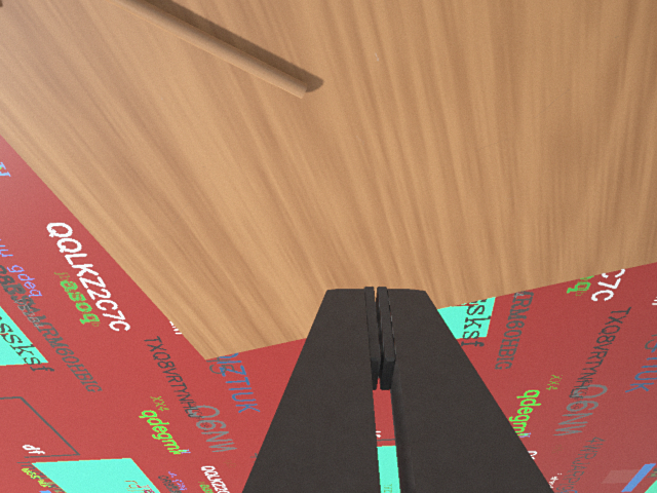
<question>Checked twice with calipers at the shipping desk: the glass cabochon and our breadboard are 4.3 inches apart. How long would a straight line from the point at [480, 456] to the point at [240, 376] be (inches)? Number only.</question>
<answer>10</answer>
